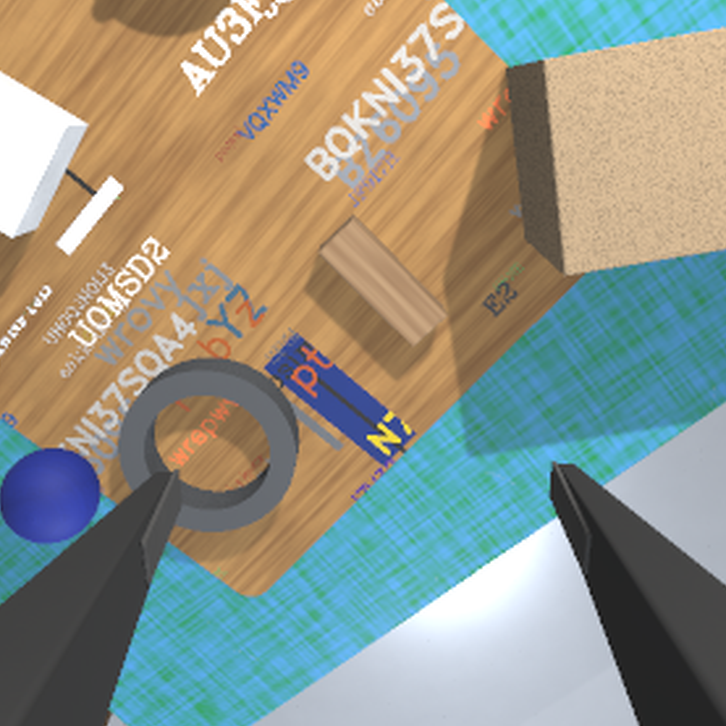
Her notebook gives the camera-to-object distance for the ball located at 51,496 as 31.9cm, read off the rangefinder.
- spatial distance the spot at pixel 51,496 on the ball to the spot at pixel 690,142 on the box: 27.4cm
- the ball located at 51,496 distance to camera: 31.9cm
